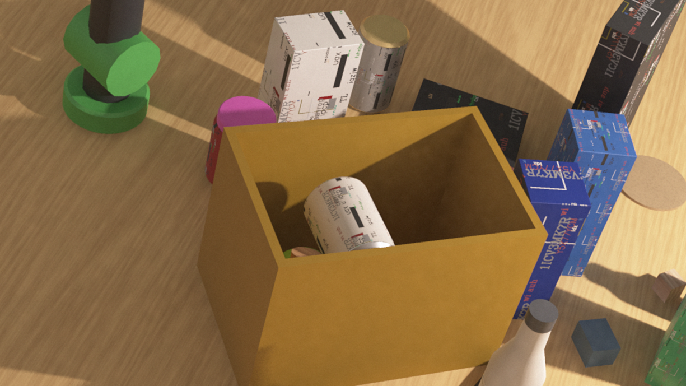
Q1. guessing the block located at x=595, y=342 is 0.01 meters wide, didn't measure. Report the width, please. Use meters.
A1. 0.05

